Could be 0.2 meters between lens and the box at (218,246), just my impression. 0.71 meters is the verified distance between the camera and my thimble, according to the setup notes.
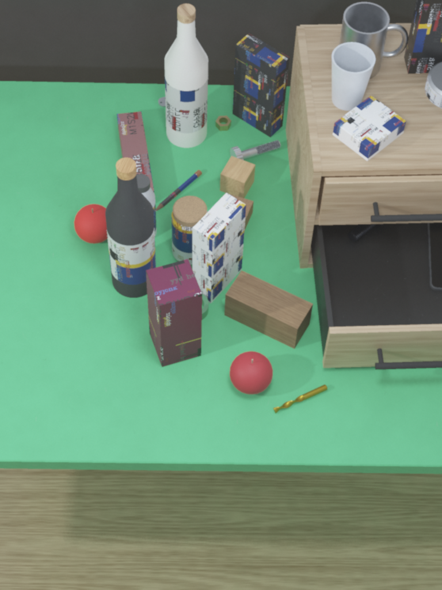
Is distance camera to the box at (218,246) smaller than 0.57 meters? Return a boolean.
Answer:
false
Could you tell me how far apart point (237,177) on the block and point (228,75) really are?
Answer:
From point (237,177) on the block to point (228,75) it is 0.5 meters.
